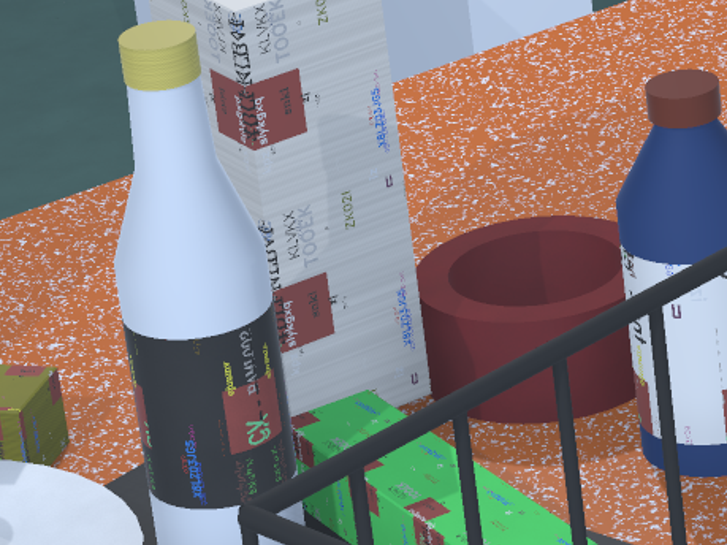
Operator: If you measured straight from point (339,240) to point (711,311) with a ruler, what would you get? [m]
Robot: 0.17 m
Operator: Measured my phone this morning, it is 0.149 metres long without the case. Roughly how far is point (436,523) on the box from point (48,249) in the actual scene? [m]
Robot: 0.43 m
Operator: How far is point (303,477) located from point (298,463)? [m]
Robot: 0.28 m
